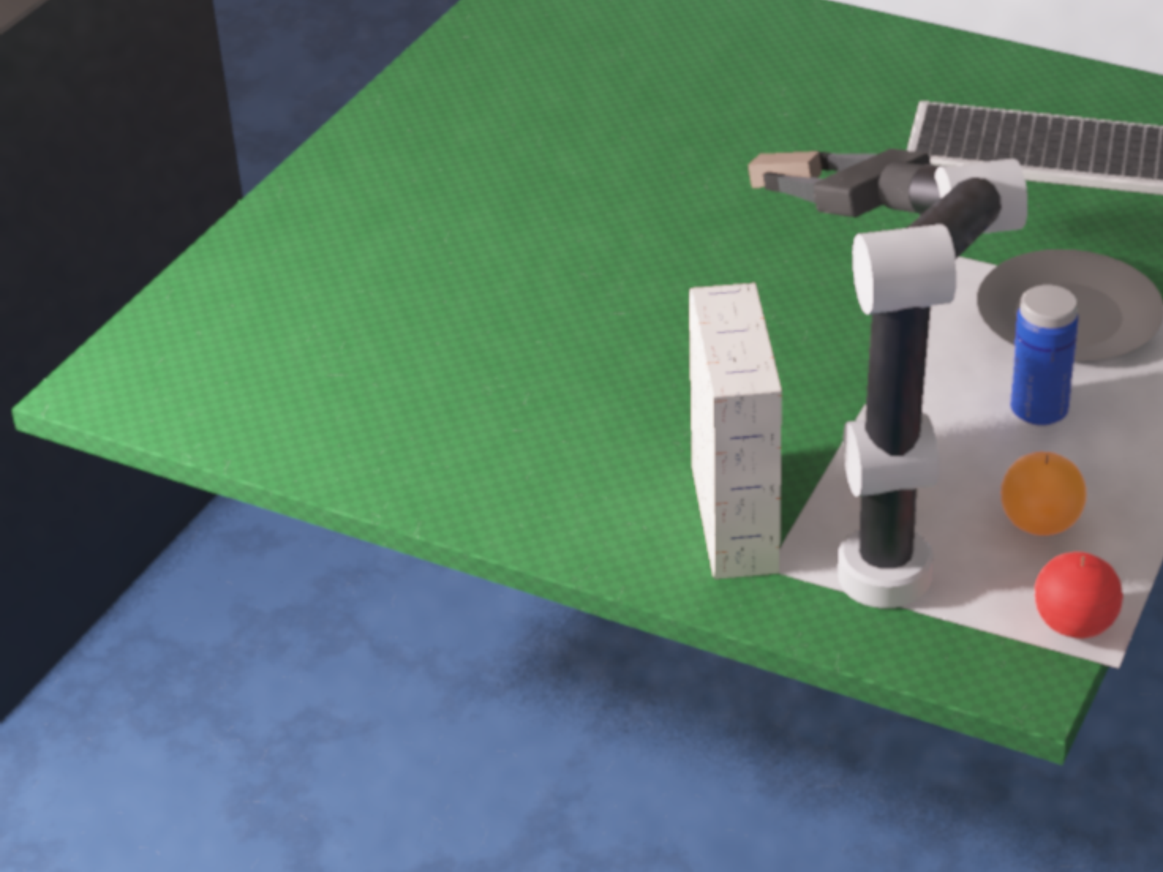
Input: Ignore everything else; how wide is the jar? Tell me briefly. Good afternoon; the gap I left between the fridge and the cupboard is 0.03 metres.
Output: It measures about 0.06 metres.
